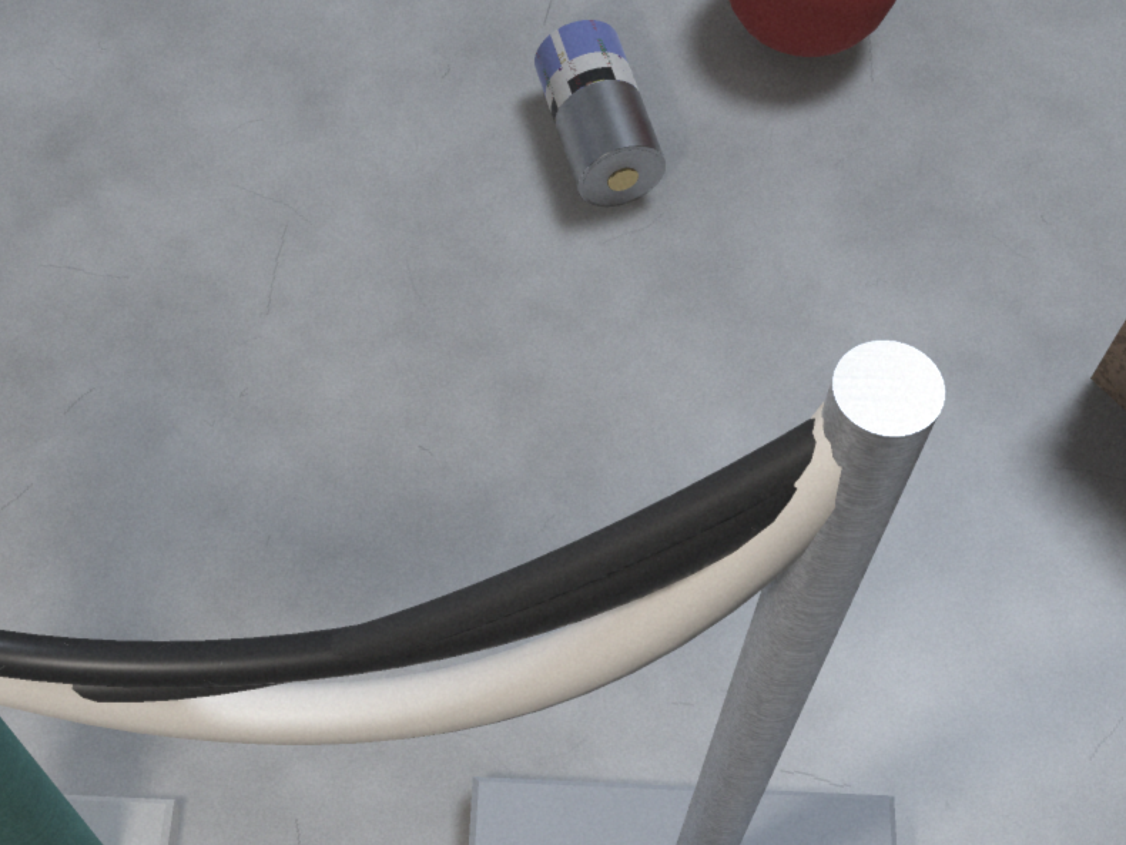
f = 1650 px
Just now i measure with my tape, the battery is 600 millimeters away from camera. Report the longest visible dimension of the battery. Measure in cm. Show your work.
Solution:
Depth: about 60.0 cm (from the question)
Opposite edges: (568, 25), (630, 201)
Size in pixels = sqrt((630 - 568)^2 + (201 - 25)^2) = 187 px
Real size = depth * size in pixels / focal length = 60.0 * 187 / 1650 = 6.8 cm
